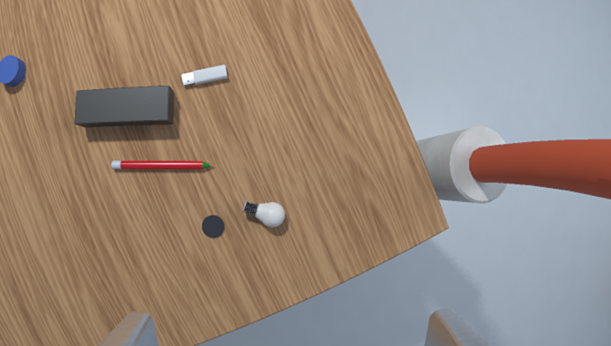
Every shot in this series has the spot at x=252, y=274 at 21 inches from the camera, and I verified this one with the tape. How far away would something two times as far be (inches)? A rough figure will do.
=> That comes to 42 inches.
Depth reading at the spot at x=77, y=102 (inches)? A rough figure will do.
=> Depth: 18 inches.
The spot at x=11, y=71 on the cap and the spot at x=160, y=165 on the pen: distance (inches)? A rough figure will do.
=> Straight line: 12 inches.
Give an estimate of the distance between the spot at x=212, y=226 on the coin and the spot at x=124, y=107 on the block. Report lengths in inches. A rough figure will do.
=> I get 8 inches.
